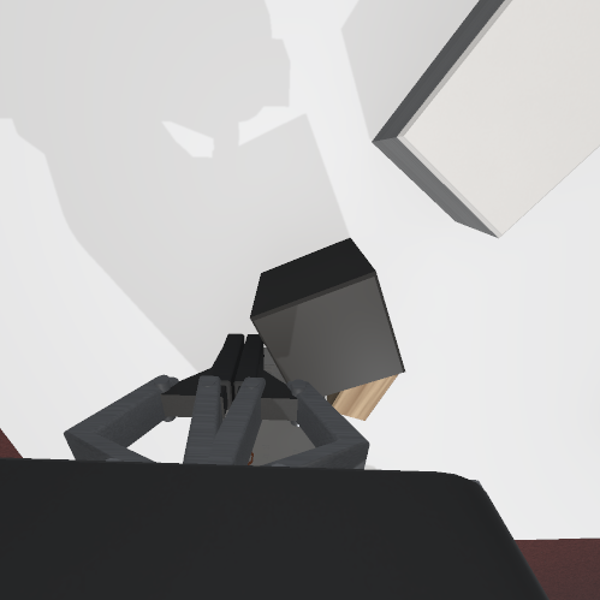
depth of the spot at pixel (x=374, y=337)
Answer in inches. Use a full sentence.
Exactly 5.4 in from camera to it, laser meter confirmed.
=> Measured from the camera, the spot at pixel (x=374, y=337) is 5.4 in away.
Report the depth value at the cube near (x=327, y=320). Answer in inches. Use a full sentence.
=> The cube near (x=327, y=320) has a depth from the camera of 5.2 in.
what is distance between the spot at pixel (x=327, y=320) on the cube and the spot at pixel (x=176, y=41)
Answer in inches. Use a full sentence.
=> Measured point to point, the spot at pixel (x=327, y=320) on the cube and the spot at pixel (x=176, y=41) are 5.9 in apart.
